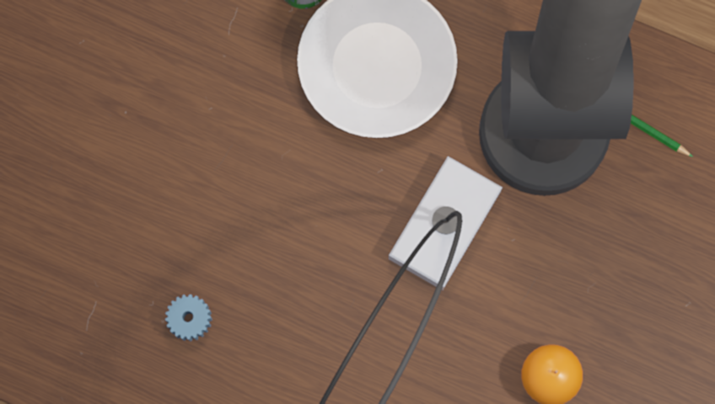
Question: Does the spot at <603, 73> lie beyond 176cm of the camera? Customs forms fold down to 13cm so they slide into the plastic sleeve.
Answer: no

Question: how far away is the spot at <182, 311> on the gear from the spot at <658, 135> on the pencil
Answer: 55cm

